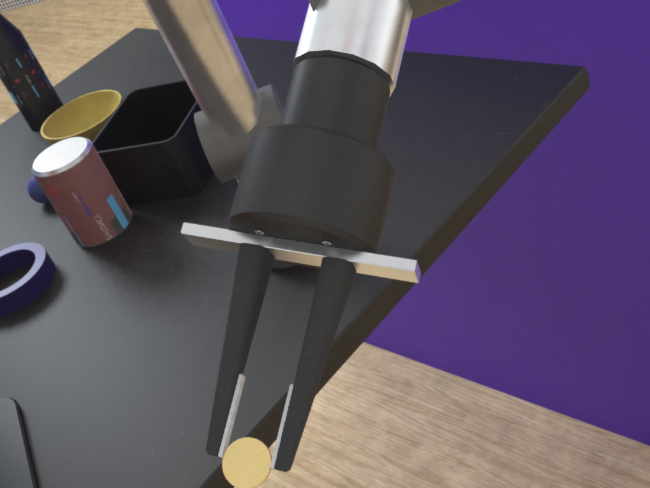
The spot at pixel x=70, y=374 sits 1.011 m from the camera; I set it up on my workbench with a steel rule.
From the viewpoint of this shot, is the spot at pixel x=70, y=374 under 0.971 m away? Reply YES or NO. NO
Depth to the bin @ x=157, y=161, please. 1.193 m.
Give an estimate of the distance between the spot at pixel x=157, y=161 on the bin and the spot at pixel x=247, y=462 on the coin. Straight line: 0.769 m.
